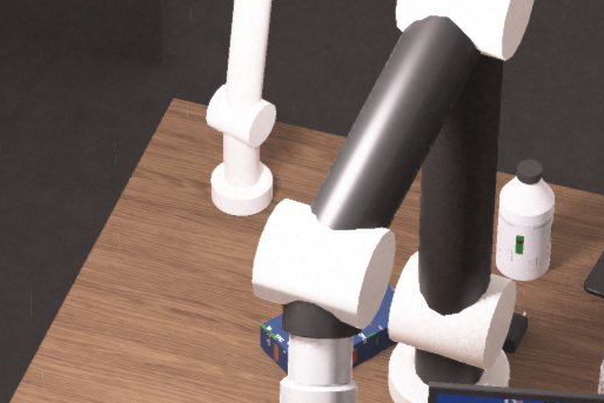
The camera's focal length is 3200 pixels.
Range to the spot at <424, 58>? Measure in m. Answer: About 3.29 meters.
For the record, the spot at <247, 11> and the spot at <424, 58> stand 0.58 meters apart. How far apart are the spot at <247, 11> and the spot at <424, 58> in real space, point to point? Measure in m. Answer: Using the given value, 0.58 meters.
